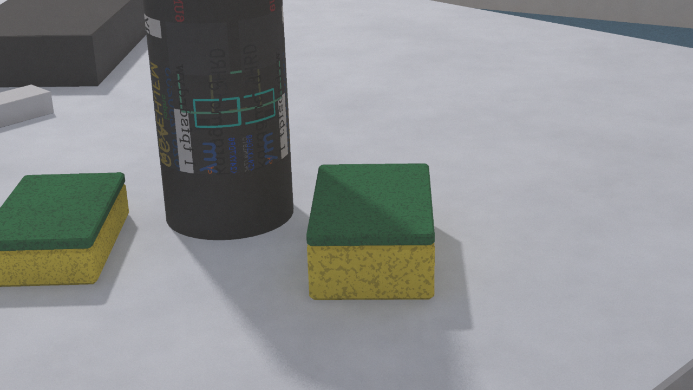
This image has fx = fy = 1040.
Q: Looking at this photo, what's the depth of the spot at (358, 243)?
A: 19.8 inches.
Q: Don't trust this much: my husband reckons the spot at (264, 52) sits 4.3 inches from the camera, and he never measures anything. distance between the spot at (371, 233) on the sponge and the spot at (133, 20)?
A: 21.9 inches.
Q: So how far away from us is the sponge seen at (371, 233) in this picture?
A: 19.8 inches.
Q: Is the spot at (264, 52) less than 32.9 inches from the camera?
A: Yes.
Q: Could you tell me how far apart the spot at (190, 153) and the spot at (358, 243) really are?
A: 4.8 inches.
